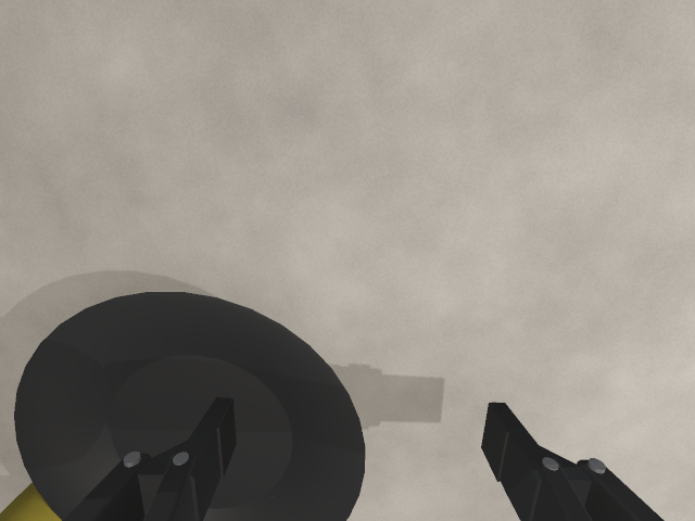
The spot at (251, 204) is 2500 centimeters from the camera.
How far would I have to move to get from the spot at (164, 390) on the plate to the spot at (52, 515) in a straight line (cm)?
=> 8.3 centimeters
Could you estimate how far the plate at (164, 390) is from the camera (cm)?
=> 15.8 centimeters
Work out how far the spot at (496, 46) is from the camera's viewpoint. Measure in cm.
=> 12.2 centimeters
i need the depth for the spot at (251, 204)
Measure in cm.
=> About 13.9 centimeters, going by the photo. Is 2500 centimeters a typo?
